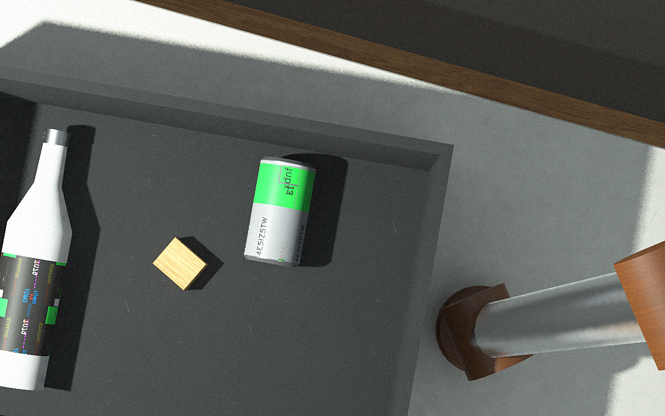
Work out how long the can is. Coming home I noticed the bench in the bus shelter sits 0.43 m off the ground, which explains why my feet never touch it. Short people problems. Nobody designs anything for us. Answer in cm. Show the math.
Distance ~ 170.3 cm
Opposite edges: (271, 263), (289, 159)
Size in pixels = sqrt((289 - 271)**2 + (263 - 159)**2) = 106 px
Focal length ~ 1480 px
Physical size = distance * size in pixels / focal length = 170.3 * 106 / 1480 = 12.2 cm
